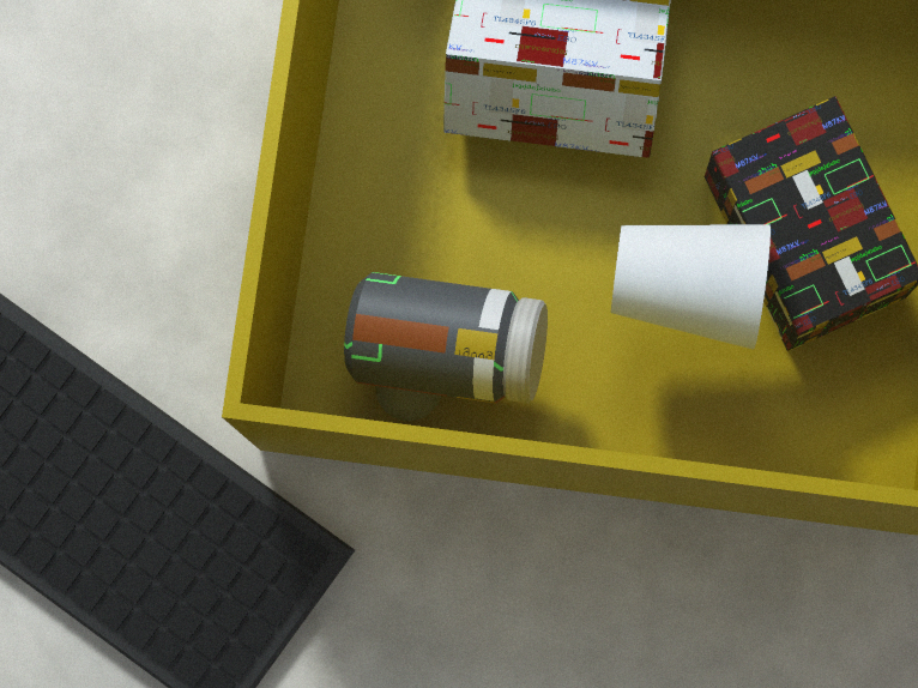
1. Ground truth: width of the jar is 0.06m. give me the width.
0.06m
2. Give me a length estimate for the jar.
Approx. 0.11m
